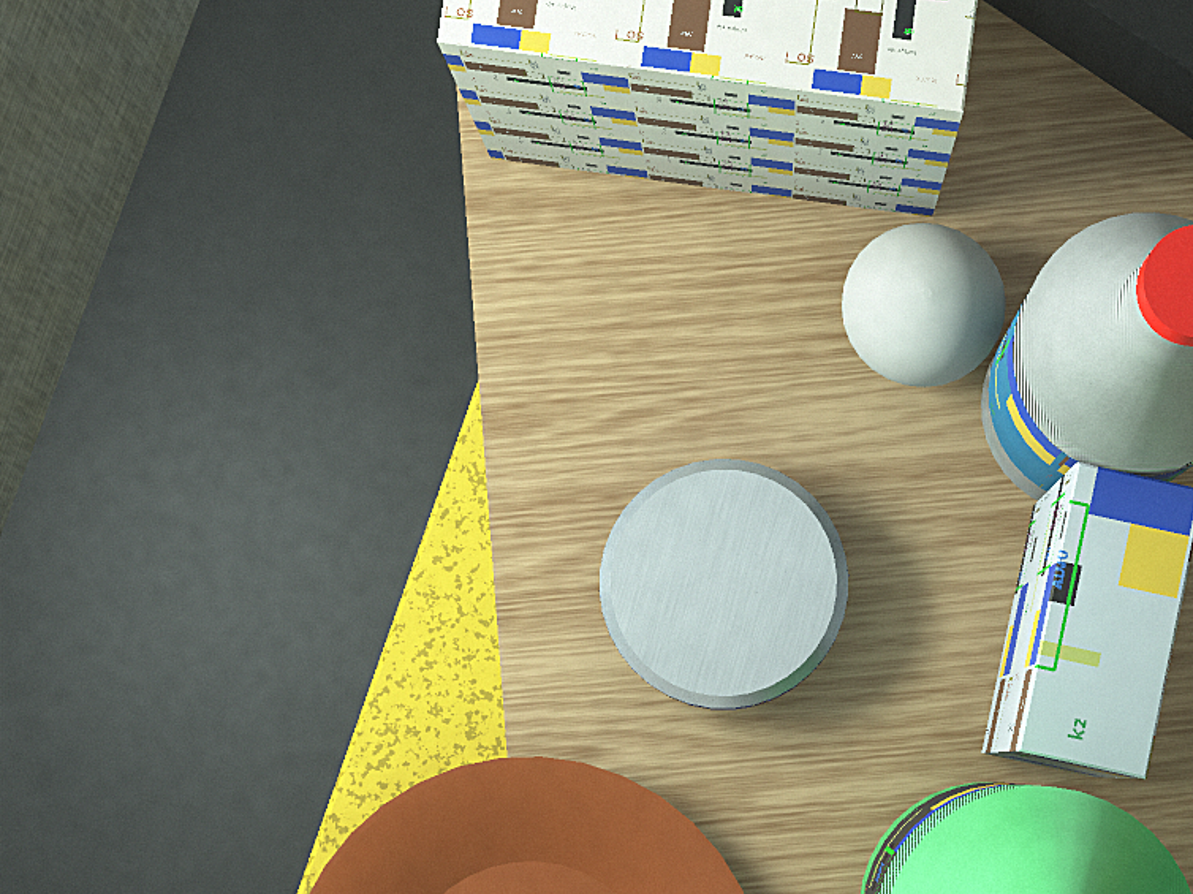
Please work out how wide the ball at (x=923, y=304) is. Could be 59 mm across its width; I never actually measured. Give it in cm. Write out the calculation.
Depth ≈ 110.5 cm
Endpoints: (865, 362), (981, 247)
Span in the image = sqrt((981 - 865)^2 + (362 - 247)^2) = 163 px
Focal length ≈ 3230 px
Real span = depth * span in the image / focal length = 110.5 * 163 / 3230 = 5.6 cm
